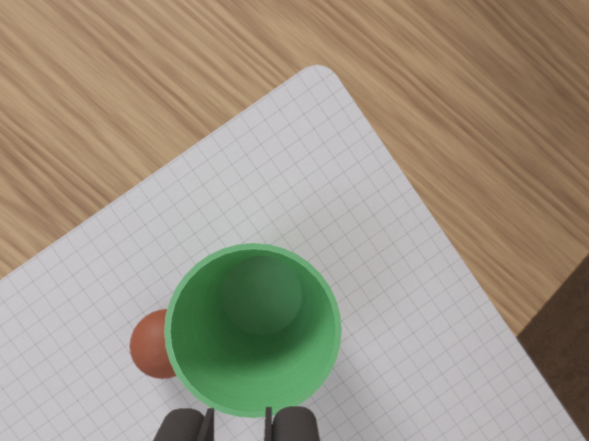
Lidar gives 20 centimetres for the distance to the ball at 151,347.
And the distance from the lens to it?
Seen from the camera, the ball at 151,347 lies at a depth of 20 centimetres.
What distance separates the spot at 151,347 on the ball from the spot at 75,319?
Going straight from the spot at 151,347 on the ball to the spot at 75,319 covers 5.5 centimetres.
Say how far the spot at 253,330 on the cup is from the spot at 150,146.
The 3D distance between the spot at 253,330 on the cup and the spot at 150,146 comes to 10.2 centimetres.
